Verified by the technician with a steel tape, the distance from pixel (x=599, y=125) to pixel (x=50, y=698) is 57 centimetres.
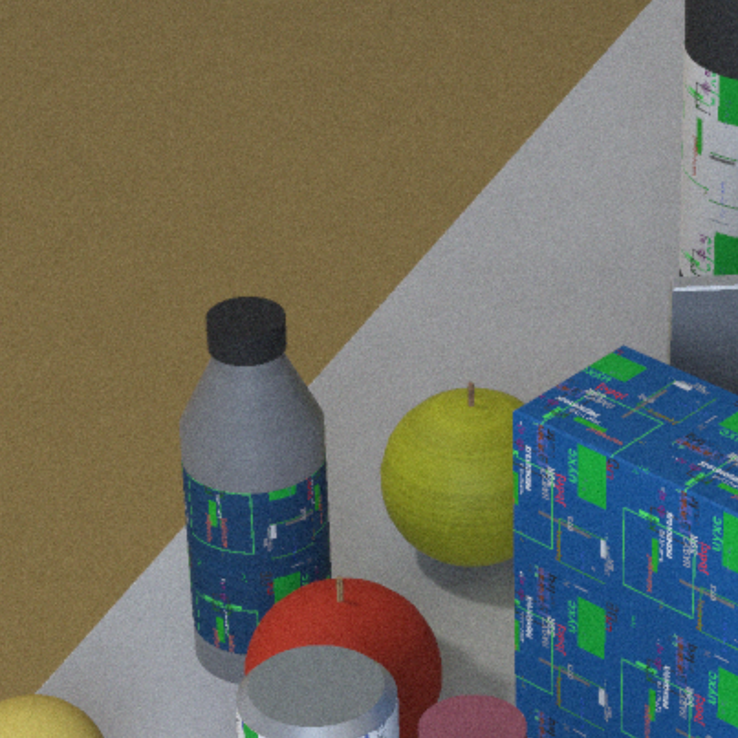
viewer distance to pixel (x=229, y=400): 121 centimetres.
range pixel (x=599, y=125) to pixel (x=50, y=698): 57 centimetres.
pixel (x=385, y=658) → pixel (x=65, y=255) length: 195 centimetres.
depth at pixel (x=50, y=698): 117 centimetres.
